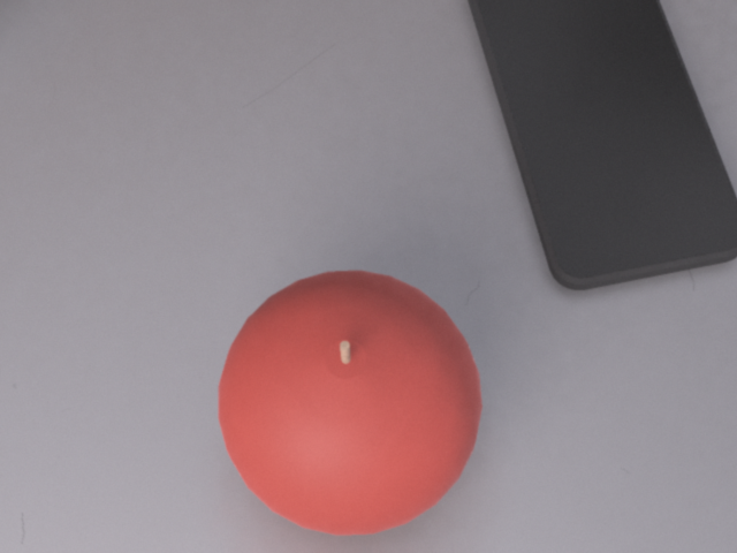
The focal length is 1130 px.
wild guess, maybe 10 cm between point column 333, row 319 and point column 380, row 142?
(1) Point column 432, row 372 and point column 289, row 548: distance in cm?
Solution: Just about 8.6 cm.
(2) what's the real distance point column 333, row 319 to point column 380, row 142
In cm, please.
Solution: Looks like 12.2 cm.
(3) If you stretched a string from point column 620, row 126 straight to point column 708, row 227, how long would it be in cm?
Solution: Around 4.9 cm, point to point.
